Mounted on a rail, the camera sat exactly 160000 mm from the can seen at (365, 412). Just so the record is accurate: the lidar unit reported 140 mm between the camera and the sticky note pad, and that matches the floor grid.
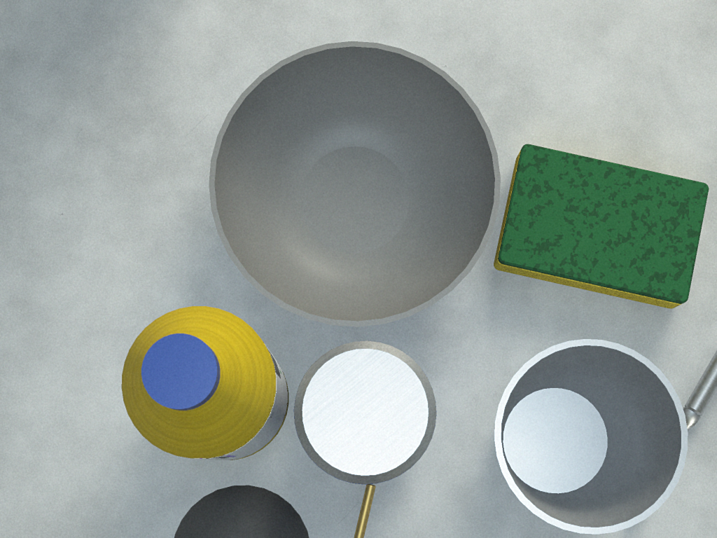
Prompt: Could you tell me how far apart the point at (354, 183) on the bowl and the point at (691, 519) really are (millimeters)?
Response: around 262 mm

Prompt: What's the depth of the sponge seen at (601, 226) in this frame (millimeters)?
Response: around 706 mm

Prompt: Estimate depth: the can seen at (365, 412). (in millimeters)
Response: It looks closer to 597 mm, so I'd double-check that 160000 mm.

